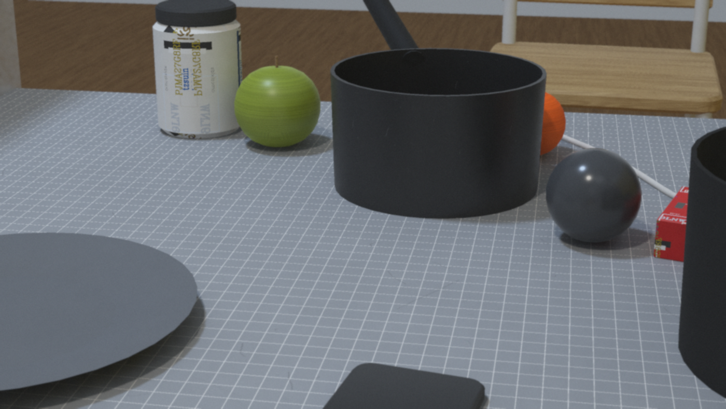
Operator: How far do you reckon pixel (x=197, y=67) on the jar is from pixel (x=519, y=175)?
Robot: ~32.9 cm
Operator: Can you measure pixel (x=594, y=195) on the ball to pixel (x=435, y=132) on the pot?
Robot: Estimated: 12.9 cm.
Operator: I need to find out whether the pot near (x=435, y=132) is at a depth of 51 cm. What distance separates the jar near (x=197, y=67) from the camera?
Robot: Estimated at 106.8 cm.
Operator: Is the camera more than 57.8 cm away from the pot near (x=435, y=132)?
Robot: Yep.
